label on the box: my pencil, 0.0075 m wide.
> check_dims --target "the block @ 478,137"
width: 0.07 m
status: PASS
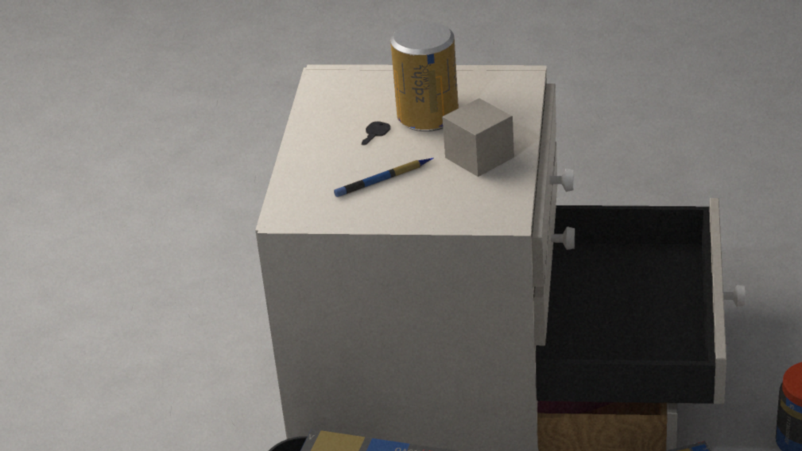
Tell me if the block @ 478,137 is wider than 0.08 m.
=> No
